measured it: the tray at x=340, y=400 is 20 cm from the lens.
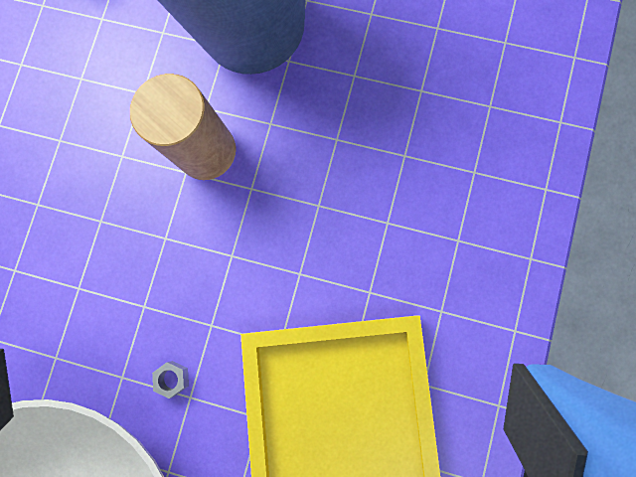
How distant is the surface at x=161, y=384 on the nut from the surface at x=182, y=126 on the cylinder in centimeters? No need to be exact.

10 cm

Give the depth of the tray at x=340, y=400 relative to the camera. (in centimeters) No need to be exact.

20 cm

